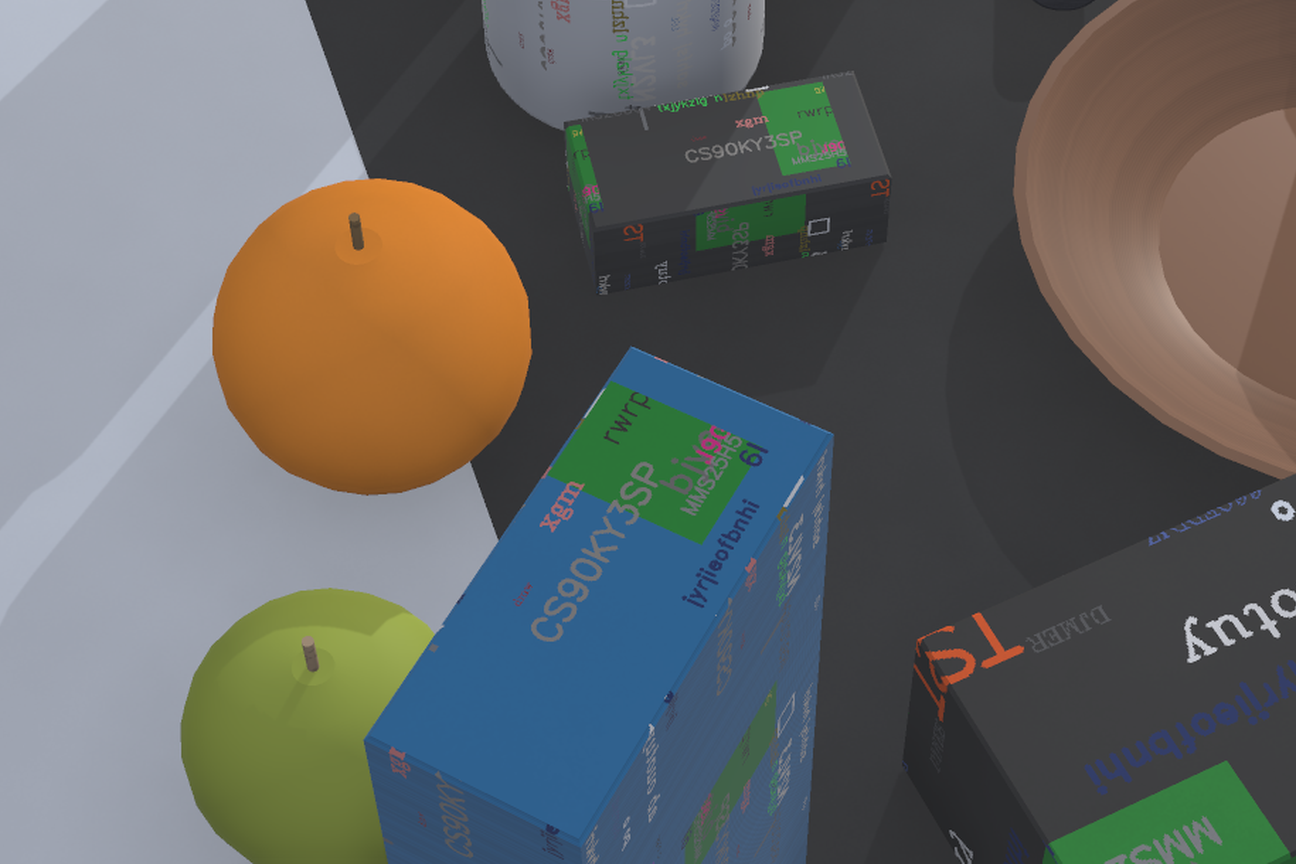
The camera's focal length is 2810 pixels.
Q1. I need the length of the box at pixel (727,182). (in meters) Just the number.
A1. 0.077

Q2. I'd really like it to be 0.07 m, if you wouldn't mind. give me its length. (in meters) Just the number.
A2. 0.077

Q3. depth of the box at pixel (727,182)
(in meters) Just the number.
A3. 0.686

